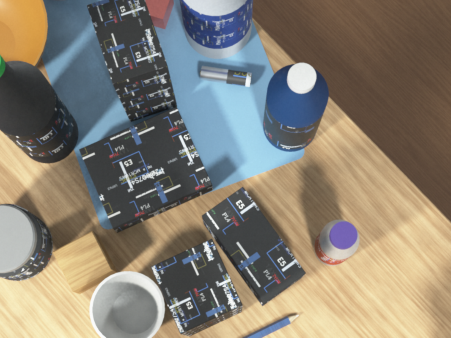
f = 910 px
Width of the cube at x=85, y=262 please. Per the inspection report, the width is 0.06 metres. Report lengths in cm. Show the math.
Physical size = 6.0 cm (as stated)
So the width is 6.0 cm.
